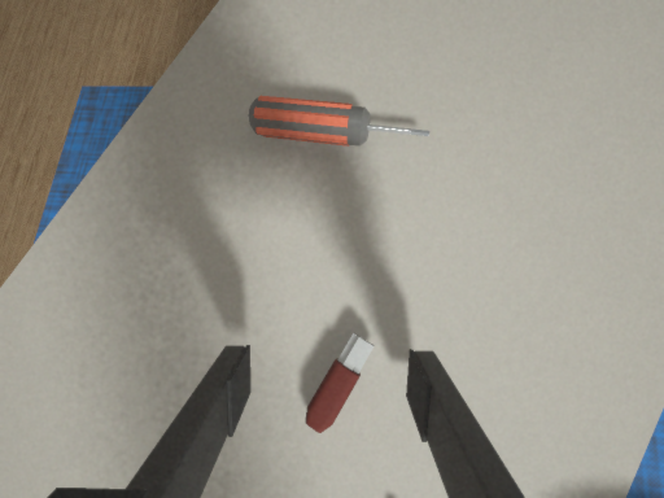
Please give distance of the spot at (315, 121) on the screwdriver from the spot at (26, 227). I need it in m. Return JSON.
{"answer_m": 1.376}
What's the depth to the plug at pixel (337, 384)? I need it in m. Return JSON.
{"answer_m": 0.15}
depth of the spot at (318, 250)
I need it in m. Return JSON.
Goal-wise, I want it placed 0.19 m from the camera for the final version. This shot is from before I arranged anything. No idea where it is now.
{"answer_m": 0.18}
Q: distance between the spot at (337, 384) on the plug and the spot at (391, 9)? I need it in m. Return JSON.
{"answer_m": 0.229}
